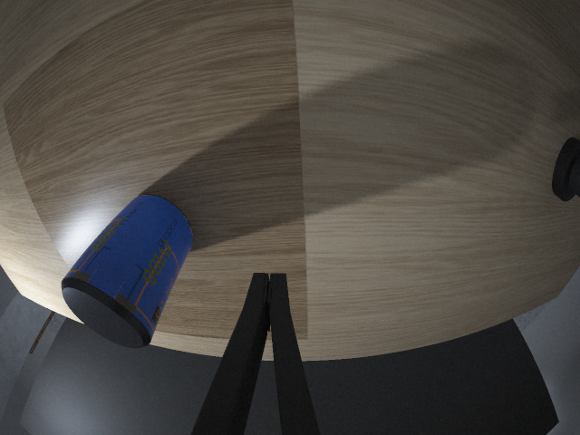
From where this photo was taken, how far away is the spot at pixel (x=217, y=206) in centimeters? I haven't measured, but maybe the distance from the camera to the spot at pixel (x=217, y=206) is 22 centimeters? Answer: 18.8
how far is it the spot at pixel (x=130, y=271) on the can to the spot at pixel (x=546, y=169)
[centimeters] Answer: 42.1
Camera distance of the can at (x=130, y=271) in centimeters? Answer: 11.6
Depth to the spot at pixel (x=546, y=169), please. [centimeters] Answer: 15.7
